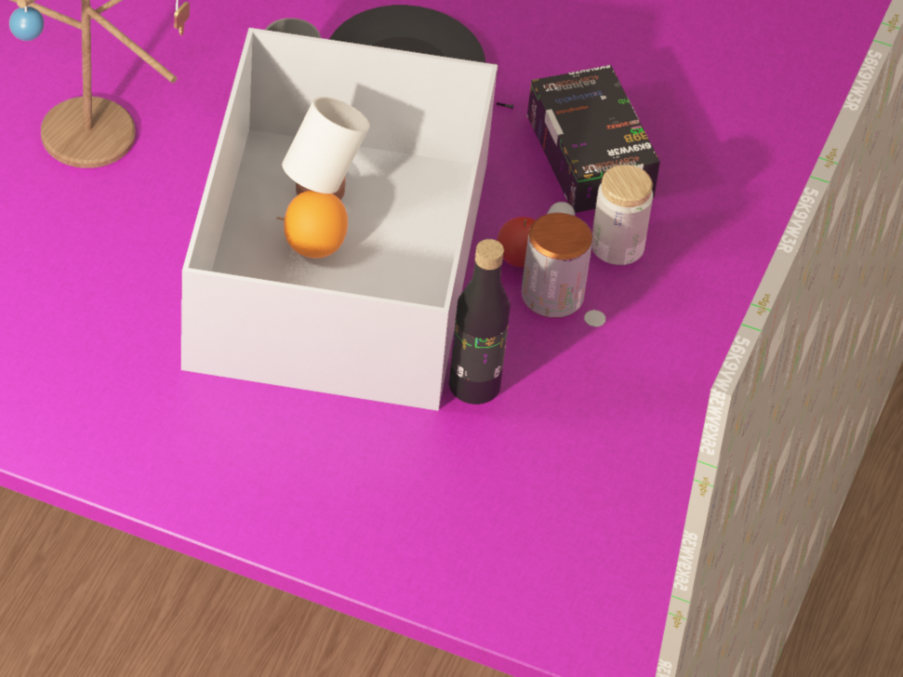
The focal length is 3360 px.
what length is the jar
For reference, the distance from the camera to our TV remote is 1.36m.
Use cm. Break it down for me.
Depth ≈ 397.2 cm
Endpoints: (614, 263), (629, 165)
Apparent size = sqrt((629 - 614)^2 + (263 - 165)^2) = 99 px
True size = depth * apparent size / focal length = 397.2 * 99 / 3360 = 11.7 cm
